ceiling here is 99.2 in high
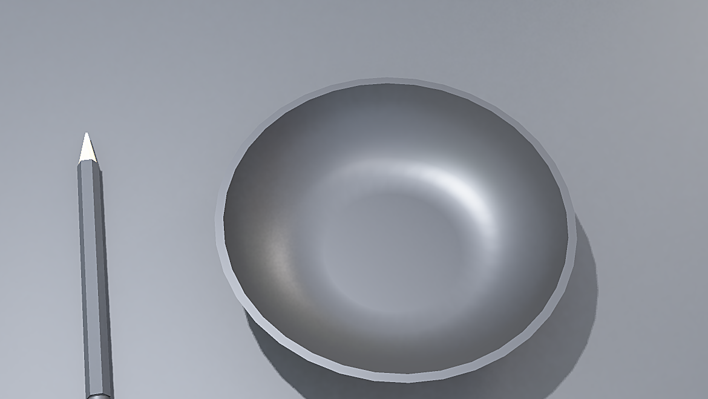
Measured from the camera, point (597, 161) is 16.4 in away.
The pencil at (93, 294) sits 14.4 in from the camera.
